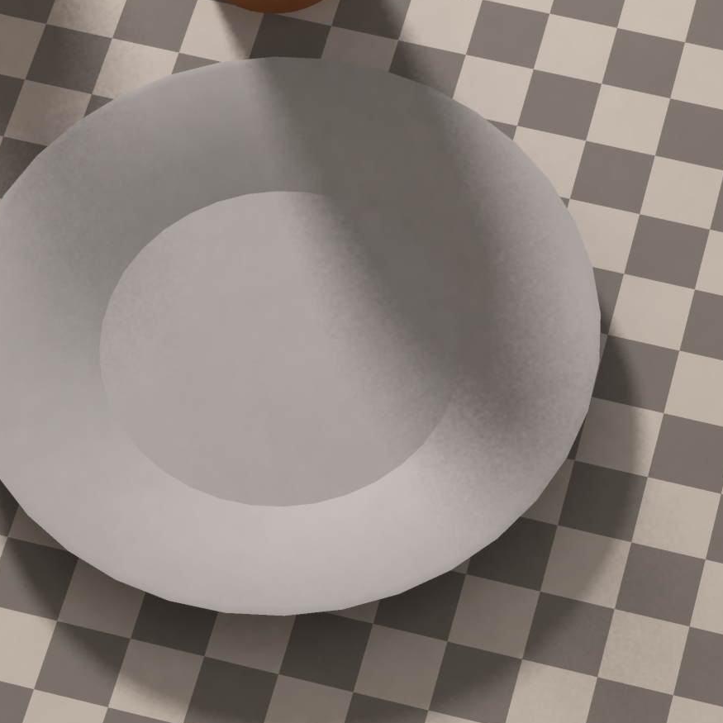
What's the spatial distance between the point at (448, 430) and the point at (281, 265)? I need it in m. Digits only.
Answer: 0.08
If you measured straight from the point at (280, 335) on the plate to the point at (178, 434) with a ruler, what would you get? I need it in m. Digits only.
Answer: 0.047
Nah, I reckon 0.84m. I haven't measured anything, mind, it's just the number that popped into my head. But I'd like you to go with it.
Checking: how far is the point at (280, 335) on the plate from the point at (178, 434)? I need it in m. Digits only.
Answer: 0.047
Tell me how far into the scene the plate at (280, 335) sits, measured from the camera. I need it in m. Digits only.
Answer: 1.045
